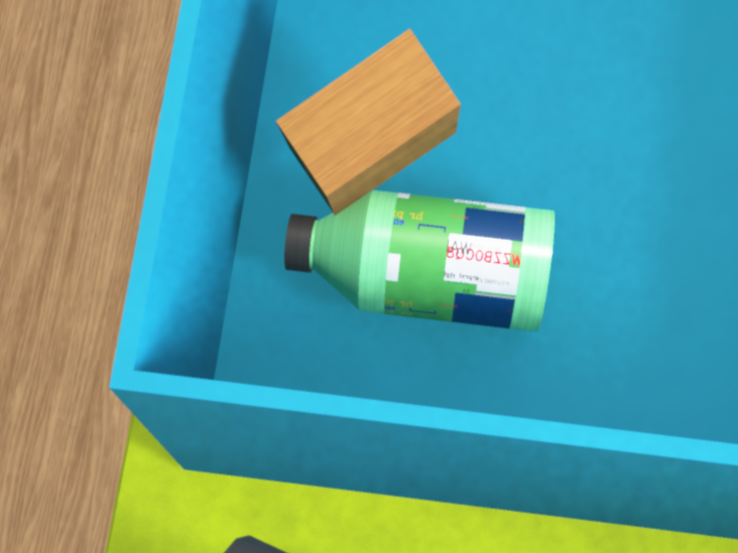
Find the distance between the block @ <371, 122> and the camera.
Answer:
22.3 inches.
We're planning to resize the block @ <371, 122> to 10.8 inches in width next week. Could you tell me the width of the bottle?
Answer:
2.5 inches.
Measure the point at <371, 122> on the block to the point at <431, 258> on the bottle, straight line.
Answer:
3.1 inches.
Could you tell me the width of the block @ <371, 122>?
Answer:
3.1 inches.
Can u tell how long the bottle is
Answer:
5.4 inches.
